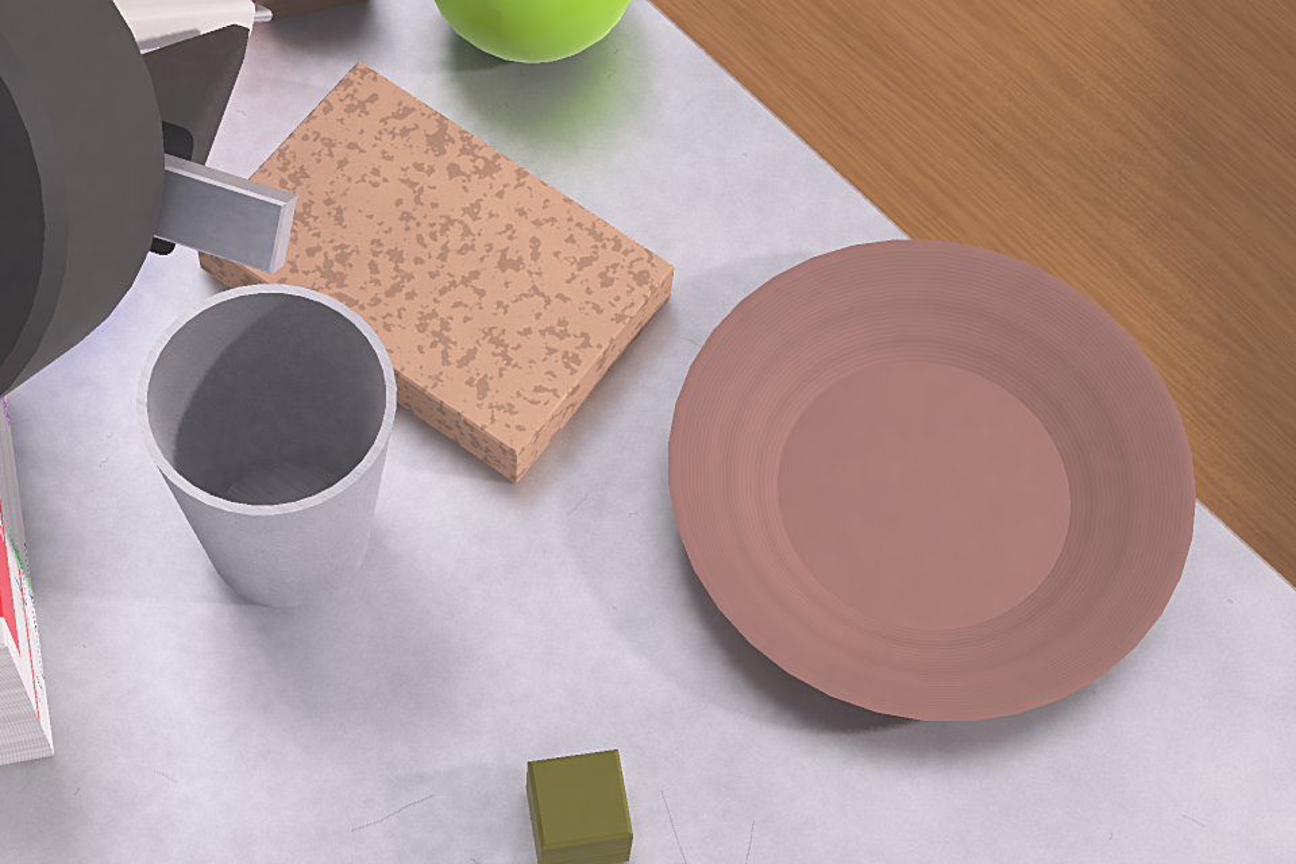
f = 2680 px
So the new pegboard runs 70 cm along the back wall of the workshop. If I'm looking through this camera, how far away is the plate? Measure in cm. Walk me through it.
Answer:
Actual size ≈ 17.2 cm
Edge pixels: (694, 361), (1168, 599)
Apparent size = √((1168 - 694)² + (599 - 361)²) = 530 px
Depth = focal length × actual size / apparent size = 2680 × 17.2 / 530 = 87.0 cm
